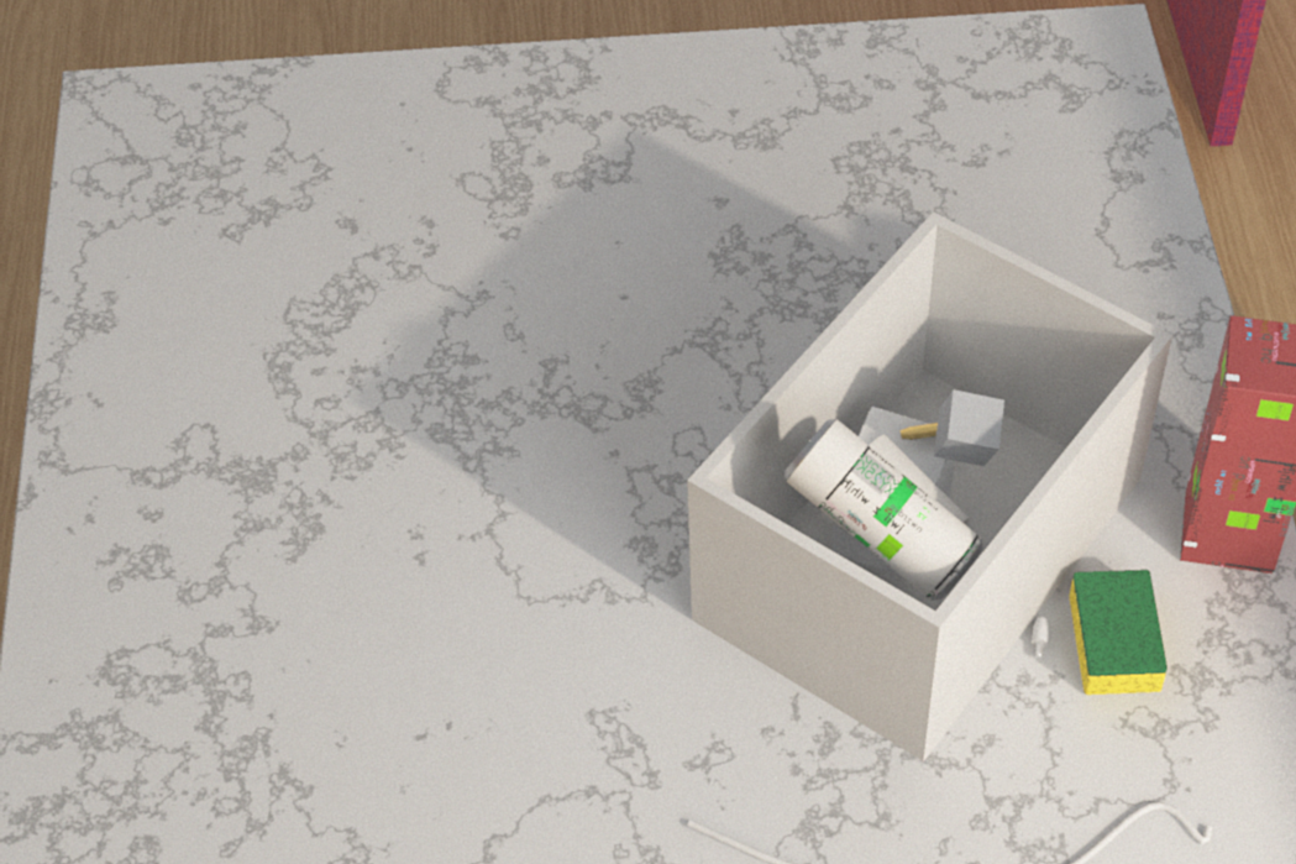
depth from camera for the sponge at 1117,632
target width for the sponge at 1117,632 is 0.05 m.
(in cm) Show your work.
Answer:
Actual size ≈ 6.1 cm
Endpoints: (1075, 638), (1159, 625)
Size in pixels = √((1159 - 1075)² + (638 - 625)²) = 85 px
Focal length ≈ 2370 px
Depth = focal length · actual size / size in pixels = 2370 · 6.1 / 85 = 170.1 cm
